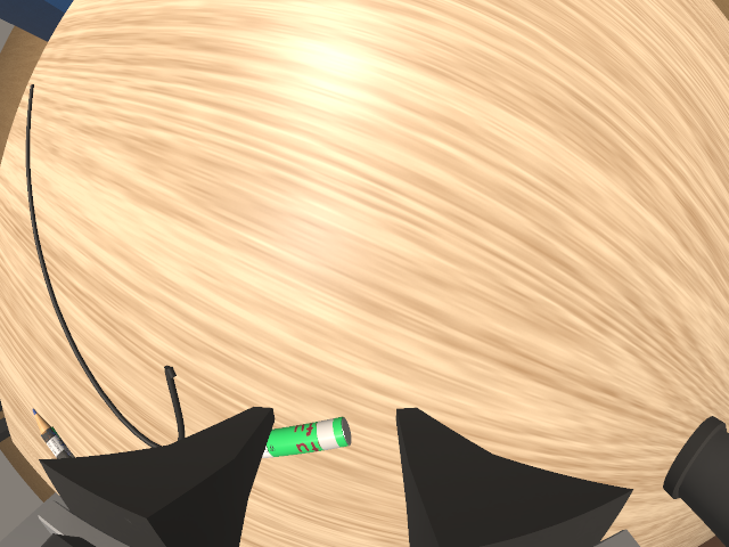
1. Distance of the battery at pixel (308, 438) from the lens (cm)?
12cm
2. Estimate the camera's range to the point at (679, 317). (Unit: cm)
12.1cm
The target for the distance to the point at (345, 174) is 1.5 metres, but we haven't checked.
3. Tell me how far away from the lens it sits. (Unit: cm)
12cm
